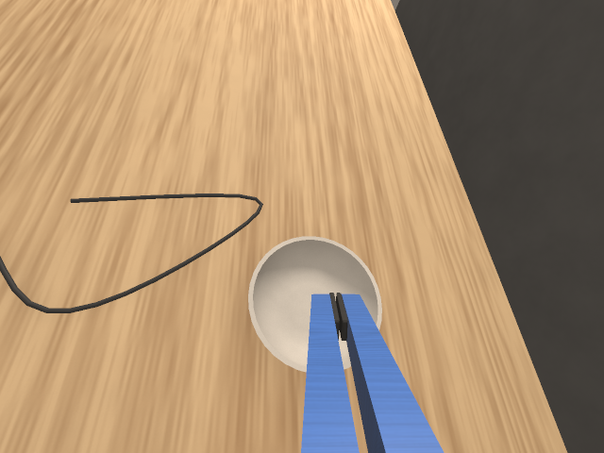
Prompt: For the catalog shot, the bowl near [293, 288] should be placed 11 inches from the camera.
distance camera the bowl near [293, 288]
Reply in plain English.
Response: 8.6 inches, roughly.

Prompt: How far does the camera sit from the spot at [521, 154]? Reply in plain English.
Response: Its depth is about 16.7 inches.

